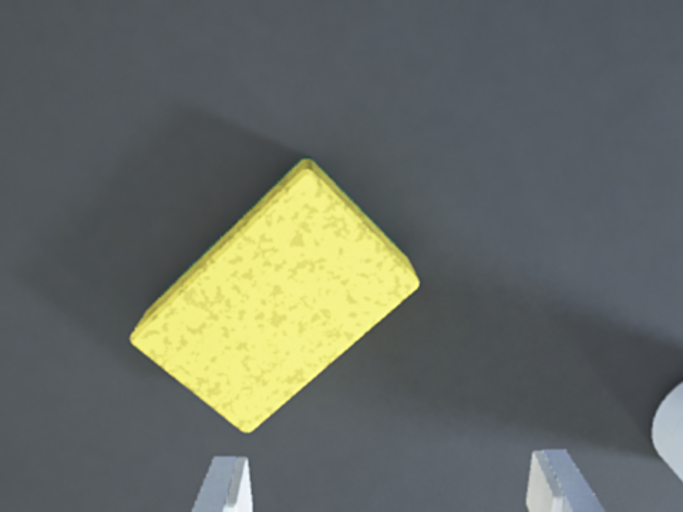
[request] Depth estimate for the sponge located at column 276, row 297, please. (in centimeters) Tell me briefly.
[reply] Approximately 24.2 centimeters.
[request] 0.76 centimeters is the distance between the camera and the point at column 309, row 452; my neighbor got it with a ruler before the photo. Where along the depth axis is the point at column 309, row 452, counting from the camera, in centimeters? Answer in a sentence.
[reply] 0.76 centimeters can't be right. It looks like about 31 centimeters.
